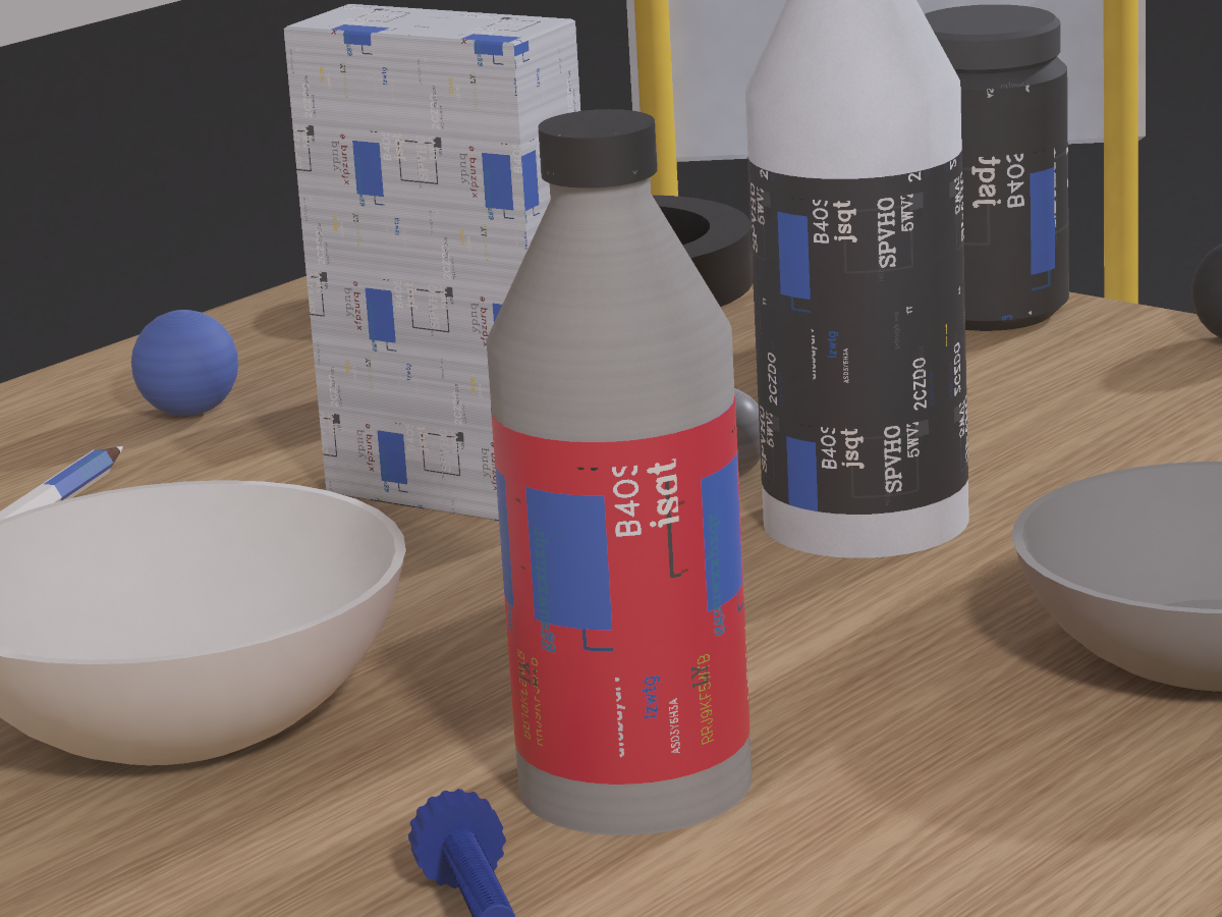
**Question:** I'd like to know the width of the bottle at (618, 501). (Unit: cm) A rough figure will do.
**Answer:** About 6 cm.

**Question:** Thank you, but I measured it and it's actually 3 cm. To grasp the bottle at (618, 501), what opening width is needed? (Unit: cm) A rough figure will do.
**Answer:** 3 cm.

